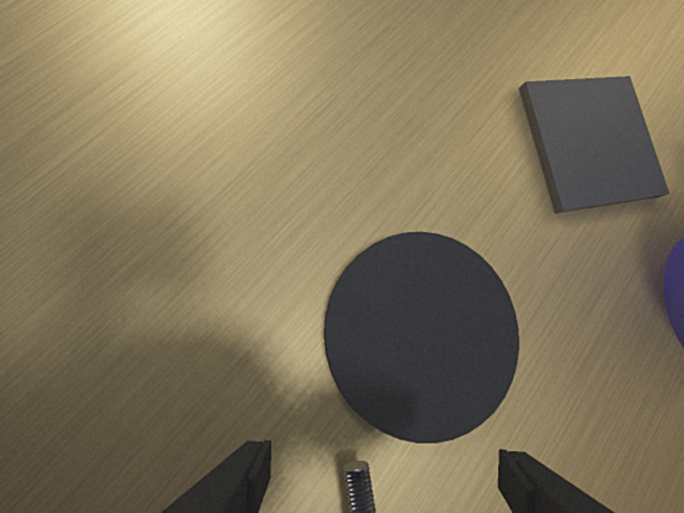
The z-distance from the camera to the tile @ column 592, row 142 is 21.1 centimeters.
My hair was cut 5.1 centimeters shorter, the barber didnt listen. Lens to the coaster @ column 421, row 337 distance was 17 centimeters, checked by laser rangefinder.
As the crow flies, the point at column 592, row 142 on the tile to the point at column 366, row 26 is 13.2 centimeters.
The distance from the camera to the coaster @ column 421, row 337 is 17 centimeters.
